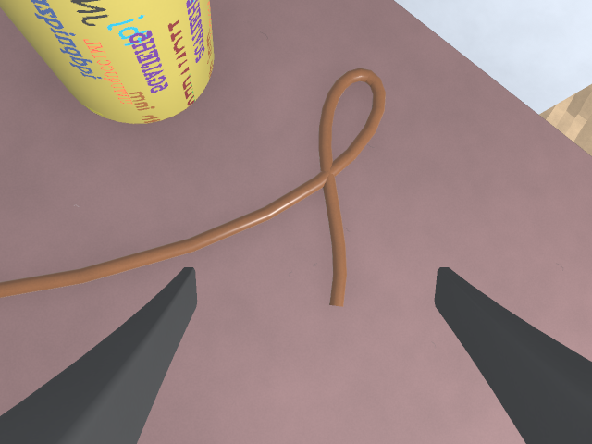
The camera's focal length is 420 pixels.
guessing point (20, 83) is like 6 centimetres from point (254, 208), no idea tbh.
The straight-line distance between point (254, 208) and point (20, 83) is 13 centimetres.
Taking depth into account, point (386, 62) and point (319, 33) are 4 centimetres apart.
